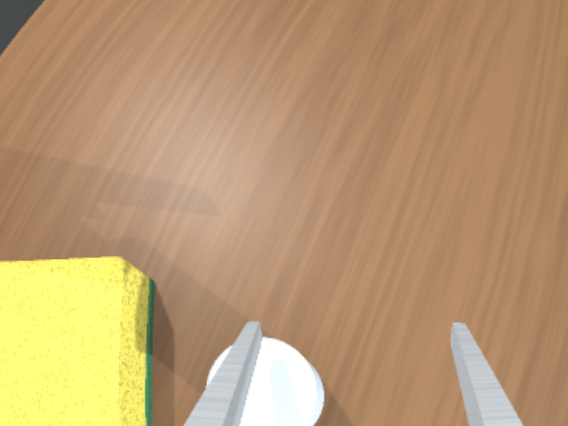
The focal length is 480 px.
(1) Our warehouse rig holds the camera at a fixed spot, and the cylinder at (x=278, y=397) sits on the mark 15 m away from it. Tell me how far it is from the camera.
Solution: That 15 m doesn't fit this picture. I'd estimate 14.7 centimetres.
